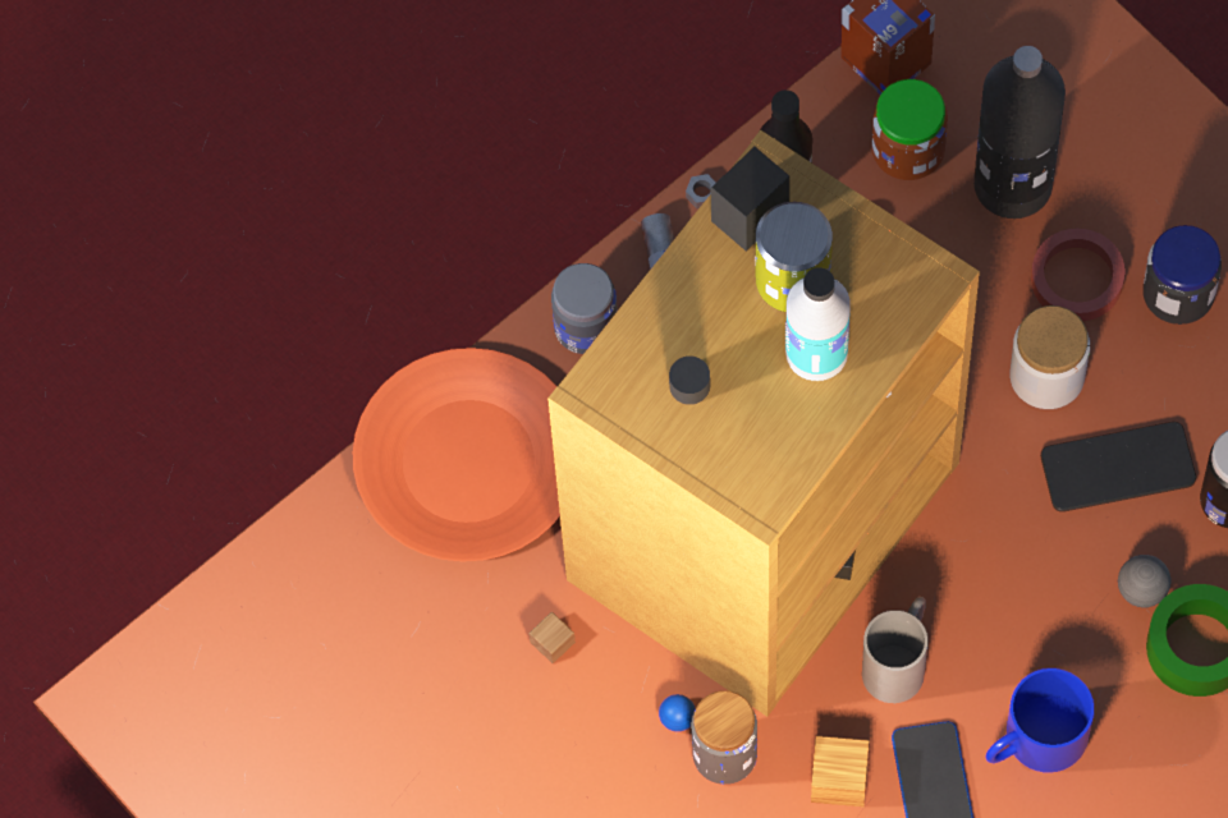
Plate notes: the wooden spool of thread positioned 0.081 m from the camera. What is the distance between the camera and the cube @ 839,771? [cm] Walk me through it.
Physical span: about 5.4 cm
Edges: (814, 769), (865, 773)
Span in the image = sqrt((865 - 814)^2 + (773 - 769)^2) = 51 px
Focal length: about 4900 px
Depth = focal length * physical span / span in the image = 4900 * 5.4 / 51 = 518.8 cm
